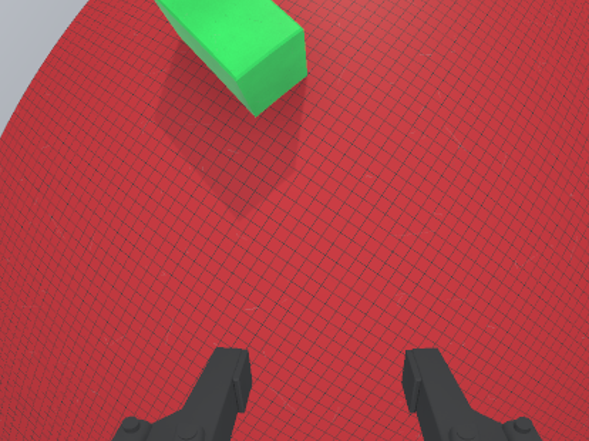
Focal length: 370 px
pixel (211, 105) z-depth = 227 millimeters.
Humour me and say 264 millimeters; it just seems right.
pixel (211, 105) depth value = 227 millimeters.
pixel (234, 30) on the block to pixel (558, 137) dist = 220 millimeters.
